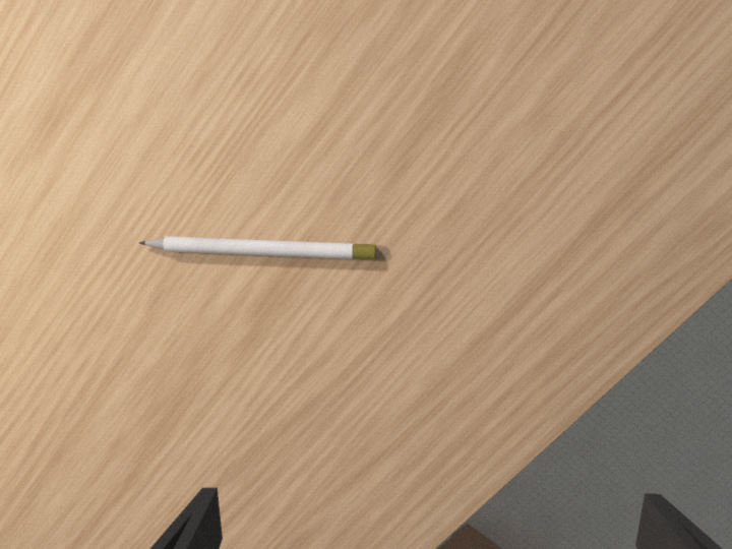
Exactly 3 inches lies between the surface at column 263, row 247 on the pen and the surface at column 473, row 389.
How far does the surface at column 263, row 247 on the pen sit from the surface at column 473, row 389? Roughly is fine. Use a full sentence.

The surface at column 263, row 247 on the pen and the surface at column 473, row 389 are 3 inches apart.

